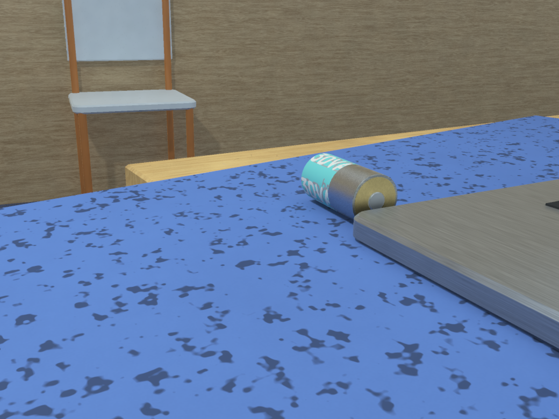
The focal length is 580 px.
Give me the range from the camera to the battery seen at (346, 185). about 278 millimeters
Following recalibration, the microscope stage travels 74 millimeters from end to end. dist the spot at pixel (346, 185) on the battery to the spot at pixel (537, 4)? about 3263 millimeters
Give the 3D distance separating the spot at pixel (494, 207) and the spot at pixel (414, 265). about 71 millimeters
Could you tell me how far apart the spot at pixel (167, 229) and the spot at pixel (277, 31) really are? about 2470 millimeters
